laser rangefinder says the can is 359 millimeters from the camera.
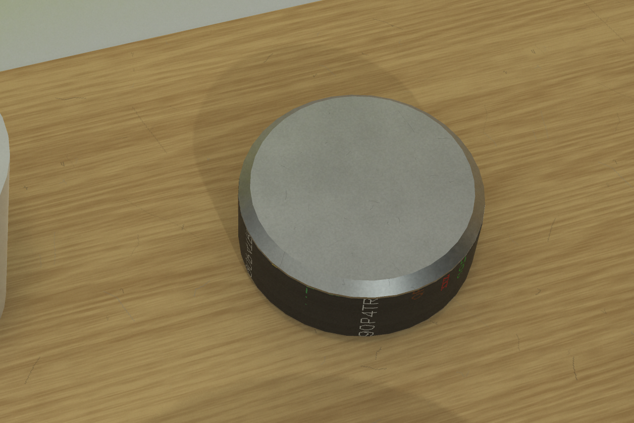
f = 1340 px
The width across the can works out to 66 millimeters.
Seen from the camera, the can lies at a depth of 359 millimeters.
